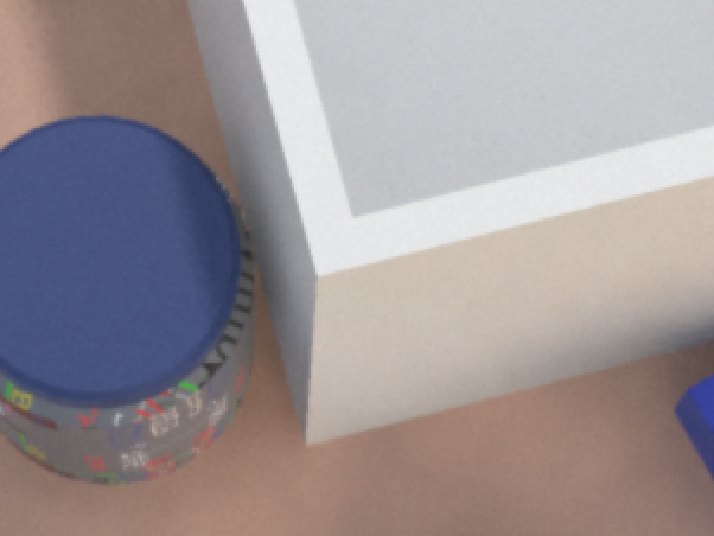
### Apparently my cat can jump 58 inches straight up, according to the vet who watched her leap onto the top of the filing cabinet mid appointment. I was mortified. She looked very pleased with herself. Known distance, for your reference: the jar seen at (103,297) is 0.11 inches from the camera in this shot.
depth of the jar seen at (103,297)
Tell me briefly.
It looks closer to 34.7 inches, so I'd double-check that 0.11 inches.

